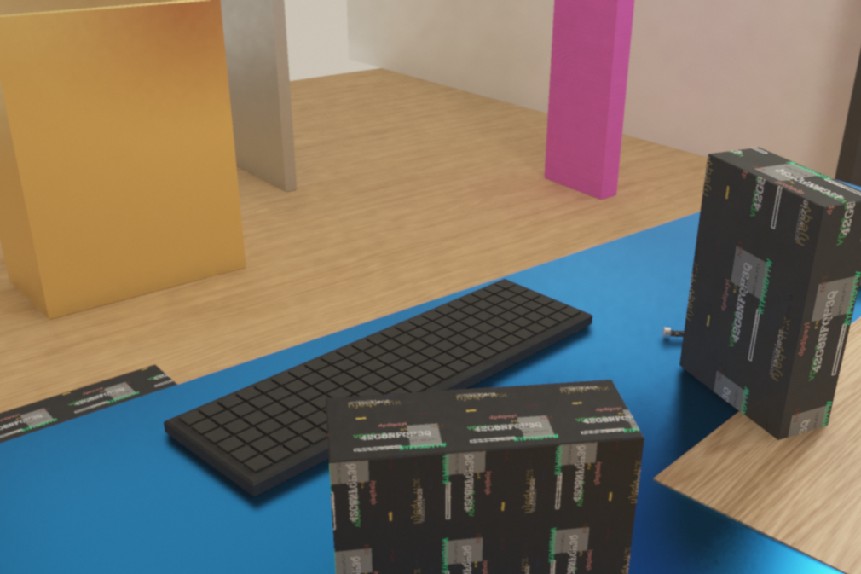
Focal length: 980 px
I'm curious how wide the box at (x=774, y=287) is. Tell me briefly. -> Probably around 15.8cm.
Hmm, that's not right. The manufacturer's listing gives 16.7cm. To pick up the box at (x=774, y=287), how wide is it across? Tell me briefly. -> 16.7cm
